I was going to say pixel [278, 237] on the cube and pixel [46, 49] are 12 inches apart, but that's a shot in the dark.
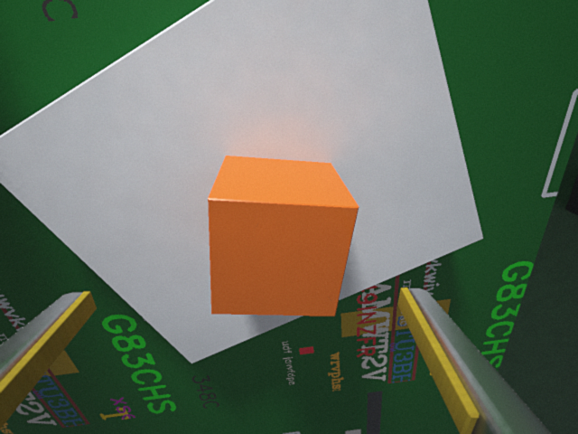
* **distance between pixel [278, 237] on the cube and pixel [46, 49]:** 6.2 inches
